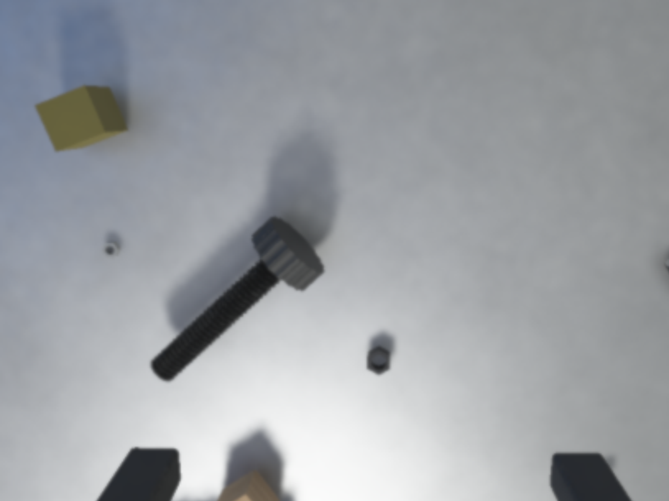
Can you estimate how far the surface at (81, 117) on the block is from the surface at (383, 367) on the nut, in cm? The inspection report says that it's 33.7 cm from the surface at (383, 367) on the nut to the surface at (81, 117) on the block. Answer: 33.7
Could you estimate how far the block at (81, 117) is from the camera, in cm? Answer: 51.8
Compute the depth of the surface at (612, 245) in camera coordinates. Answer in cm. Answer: 55.2
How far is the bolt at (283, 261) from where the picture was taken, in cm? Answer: 51.4
